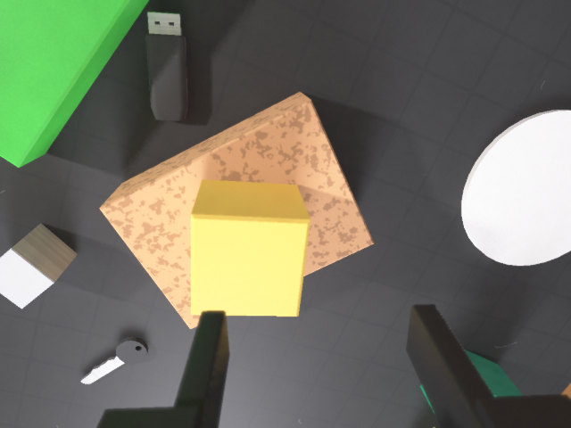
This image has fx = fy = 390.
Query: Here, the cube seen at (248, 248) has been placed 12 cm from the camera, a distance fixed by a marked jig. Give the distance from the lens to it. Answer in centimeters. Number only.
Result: 12
